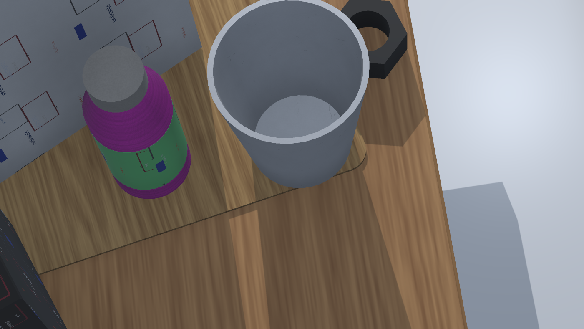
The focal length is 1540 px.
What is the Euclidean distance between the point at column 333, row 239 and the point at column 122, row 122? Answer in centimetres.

roughly 14.2 cm

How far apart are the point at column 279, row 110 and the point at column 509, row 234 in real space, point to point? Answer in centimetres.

roughly 73.1 cm

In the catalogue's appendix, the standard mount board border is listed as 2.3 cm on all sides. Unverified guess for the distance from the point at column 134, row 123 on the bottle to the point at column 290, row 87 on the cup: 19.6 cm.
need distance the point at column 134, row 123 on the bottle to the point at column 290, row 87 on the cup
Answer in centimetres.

roughly 11.9 cm

